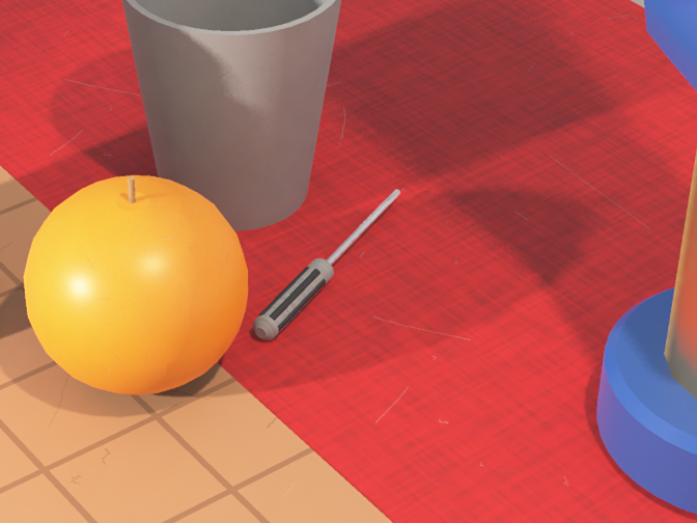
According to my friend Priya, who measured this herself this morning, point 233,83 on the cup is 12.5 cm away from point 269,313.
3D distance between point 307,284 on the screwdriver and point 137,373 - 14 cm
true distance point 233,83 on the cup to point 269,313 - 12.5 cm
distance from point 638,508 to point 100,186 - 31.2 cm
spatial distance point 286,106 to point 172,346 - 18.1 cm
